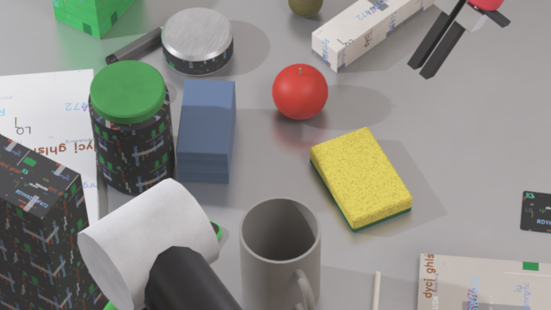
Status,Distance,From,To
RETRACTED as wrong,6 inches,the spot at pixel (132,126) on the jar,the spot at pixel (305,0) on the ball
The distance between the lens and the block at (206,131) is 72.2 inches.
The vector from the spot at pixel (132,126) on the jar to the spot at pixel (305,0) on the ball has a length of 13.1 inches.
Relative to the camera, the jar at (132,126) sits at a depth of 69.2 inches.
